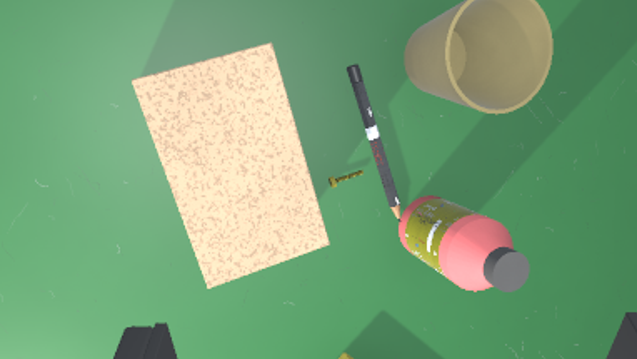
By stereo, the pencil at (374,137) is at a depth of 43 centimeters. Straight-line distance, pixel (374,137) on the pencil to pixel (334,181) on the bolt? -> Roughly 5 centimeters.
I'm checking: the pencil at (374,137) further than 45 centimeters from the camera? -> No.
